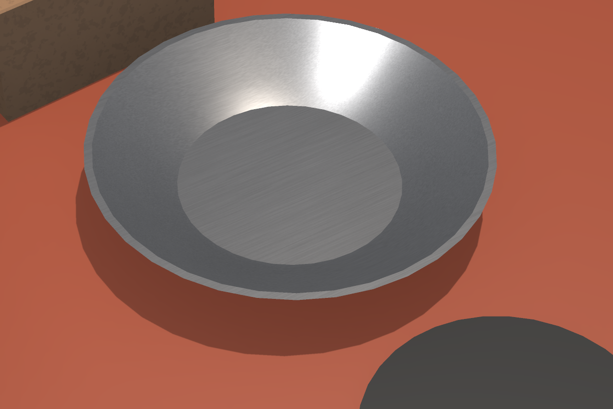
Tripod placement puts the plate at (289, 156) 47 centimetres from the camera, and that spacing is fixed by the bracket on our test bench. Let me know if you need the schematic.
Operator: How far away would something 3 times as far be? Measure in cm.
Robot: 141 centimetres
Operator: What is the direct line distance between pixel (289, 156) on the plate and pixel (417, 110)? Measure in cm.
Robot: 4.4 centimetres
